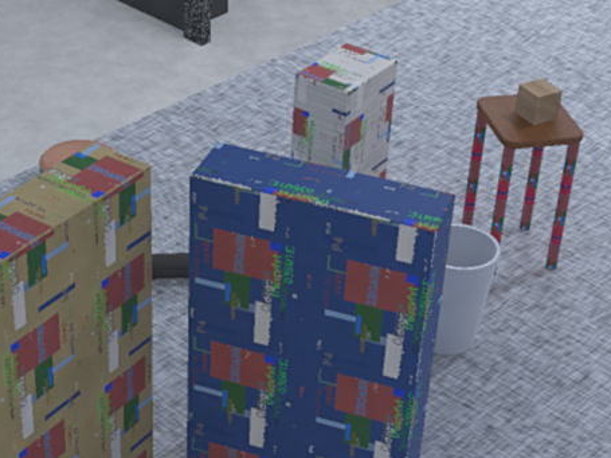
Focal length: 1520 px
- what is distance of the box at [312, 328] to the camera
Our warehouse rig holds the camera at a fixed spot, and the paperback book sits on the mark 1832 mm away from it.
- 1143 mm
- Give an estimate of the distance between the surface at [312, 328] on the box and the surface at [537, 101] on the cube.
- 430 mm
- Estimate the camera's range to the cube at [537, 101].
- 1434 mm
